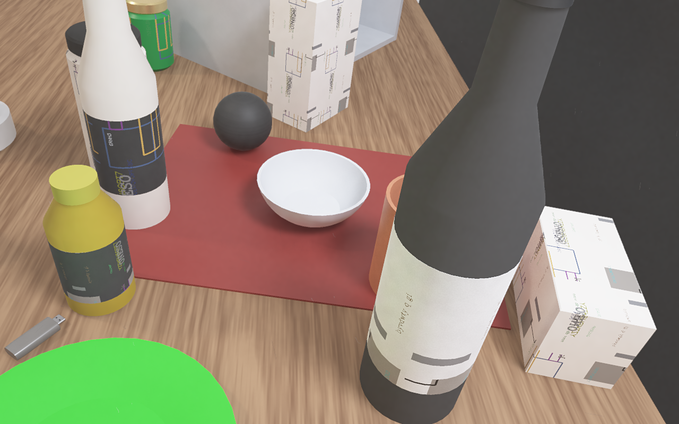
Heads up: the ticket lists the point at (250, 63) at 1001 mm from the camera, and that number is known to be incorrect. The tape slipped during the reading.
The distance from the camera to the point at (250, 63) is 733 mm.
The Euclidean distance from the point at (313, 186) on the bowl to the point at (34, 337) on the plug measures 292 mm.
